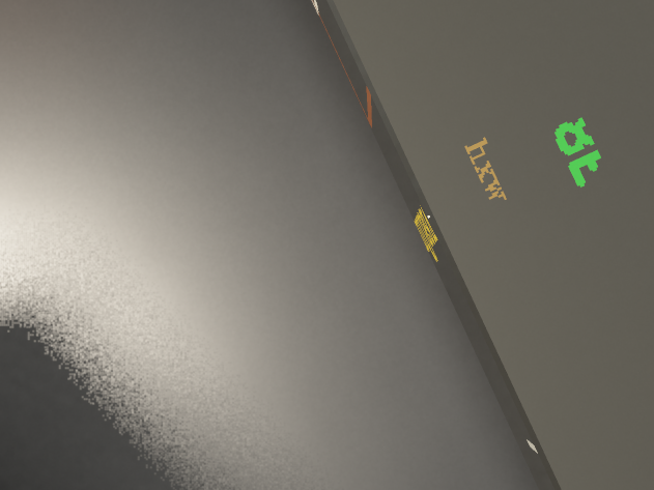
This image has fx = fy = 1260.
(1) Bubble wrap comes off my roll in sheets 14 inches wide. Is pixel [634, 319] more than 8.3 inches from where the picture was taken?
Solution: No.
